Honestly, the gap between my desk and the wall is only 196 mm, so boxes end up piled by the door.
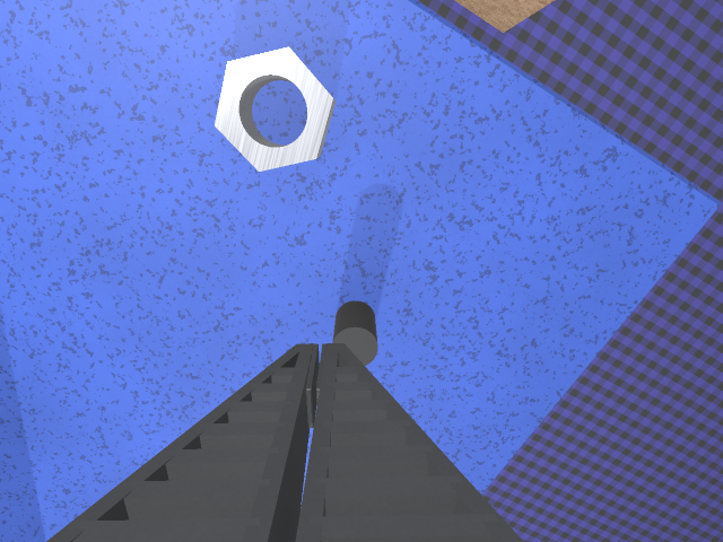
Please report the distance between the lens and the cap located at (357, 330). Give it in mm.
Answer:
176
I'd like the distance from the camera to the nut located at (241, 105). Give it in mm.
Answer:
159
